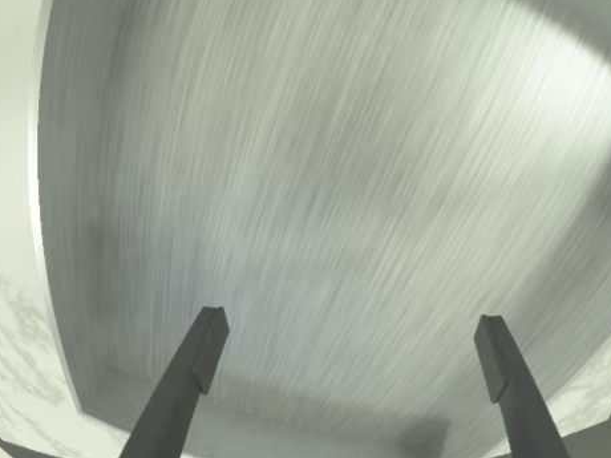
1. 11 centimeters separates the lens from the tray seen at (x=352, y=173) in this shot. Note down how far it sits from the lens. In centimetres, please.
11
